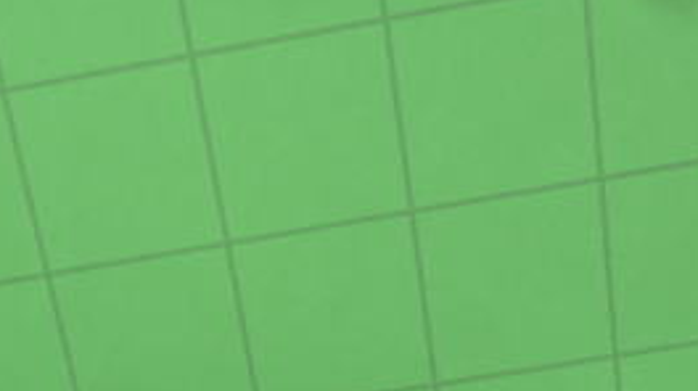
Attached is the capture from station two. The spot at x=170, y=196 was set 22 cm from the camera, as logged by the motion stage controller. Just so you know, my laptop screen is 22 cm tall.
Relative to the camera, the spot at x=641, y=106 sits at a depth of 23 cm.
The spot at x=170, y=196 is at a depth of 22 cm.
